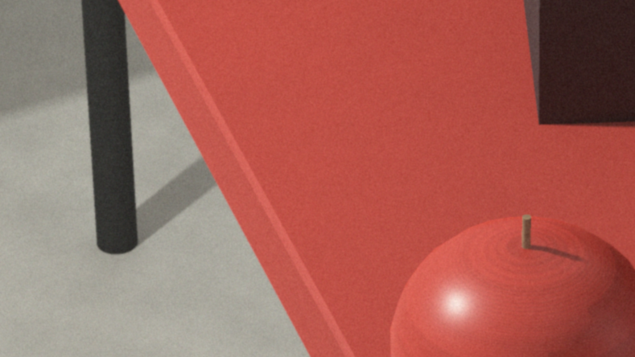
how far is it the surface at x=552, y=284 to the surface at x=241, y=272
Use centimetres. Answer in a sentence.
The direct distance between the surface at x=552, y=284 and the surface at x=241, y=272 works out to 165 centimetres.

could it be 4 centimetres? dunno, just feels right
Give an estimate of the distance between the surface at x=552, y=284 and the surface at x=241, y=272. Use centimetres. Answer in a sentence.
The distance from the surface at x=552, y=284 to the surface at x=241, y=272 is 165 centimetres.

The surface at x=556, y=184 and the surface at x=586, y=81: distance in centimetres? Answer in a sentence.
The 3D distance between the surface at x=556, y=184 and the surface at x=586, y=81 comes to 4 centimetres.

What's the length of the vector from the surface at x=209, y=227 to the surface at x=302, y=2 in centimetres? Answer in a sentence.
From the surface at x=209, y=227 to the surface at x=302, y=2 it is 144 centimetres.

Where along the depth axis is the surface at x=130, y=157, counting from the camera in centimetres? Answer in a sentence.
The z-distance from the camera to the surface at x=130, y=157 is 283 centimetres.

